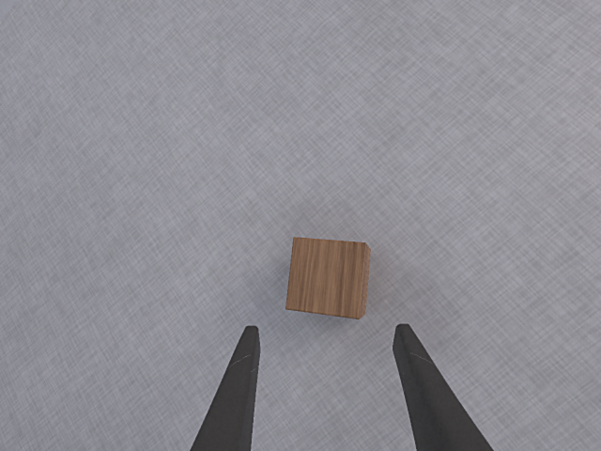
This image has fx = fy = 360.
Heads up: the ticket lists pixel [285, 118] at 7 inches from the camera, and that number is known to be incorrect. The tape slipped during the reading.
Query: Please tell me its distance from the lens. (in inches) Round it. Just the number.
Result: 11
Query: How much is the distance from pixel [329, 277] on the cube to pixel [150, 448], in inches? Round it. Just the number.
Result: 7
